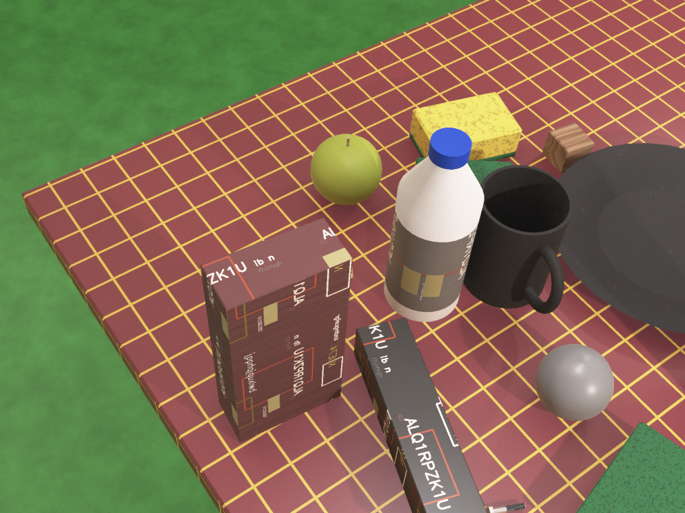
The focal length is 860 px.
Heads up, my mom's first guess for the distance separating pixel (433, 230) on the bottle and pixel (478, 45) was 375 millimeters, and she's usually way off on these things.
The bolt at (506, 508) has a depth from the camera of 635 millimeters.
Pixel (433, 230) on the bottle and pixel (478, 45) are 409 millimeters apart.
